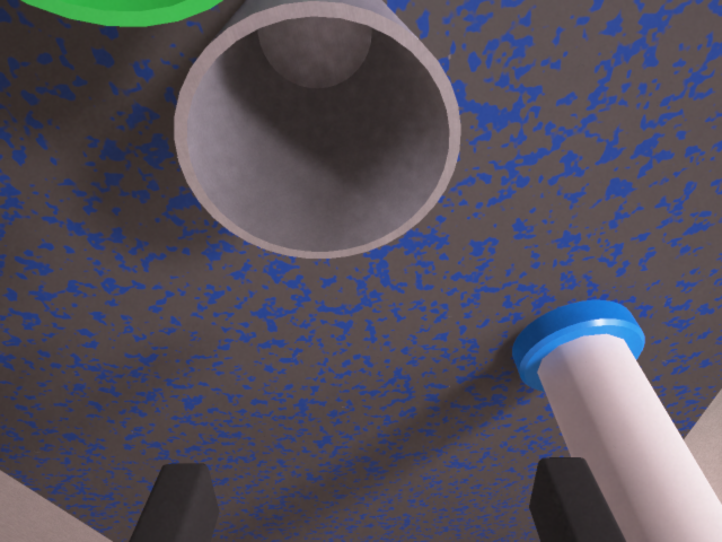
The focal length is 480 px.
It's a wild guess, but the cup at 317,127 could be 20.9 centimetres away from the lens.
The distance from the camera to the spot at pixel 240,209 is 14.6 centimetres.
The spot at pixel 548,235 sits 28.9 centimetres from the camera.
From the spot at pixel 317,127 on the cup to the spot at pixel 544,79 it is 10.9 centimetres.
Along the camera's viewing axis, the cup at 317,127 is 19.3 centimetres out.
